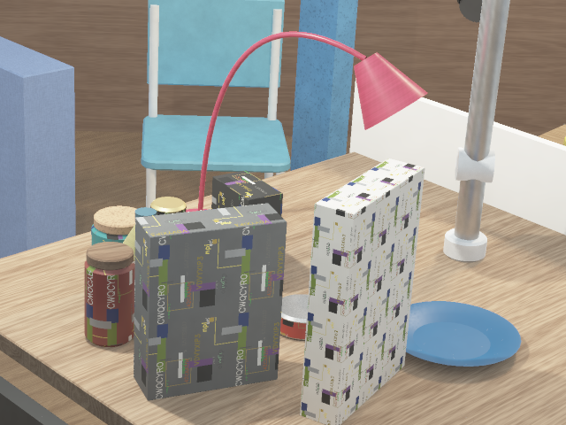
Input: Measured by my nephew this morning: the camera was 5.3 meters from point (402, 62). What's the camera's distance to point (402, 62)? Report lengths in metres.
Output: 5.3 meters.
